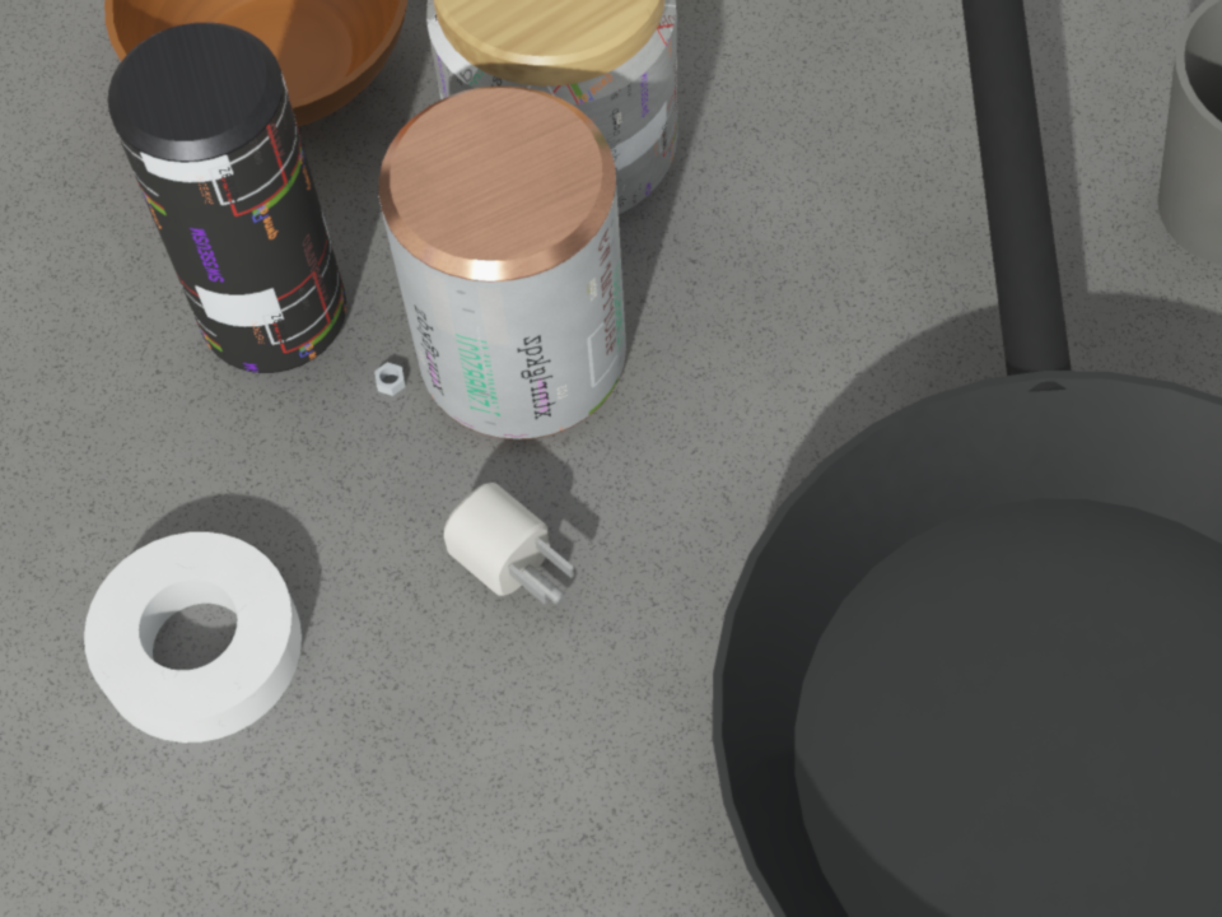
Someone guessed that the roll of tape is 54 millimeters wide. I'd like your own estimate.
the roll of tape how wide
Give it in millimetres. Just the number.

65

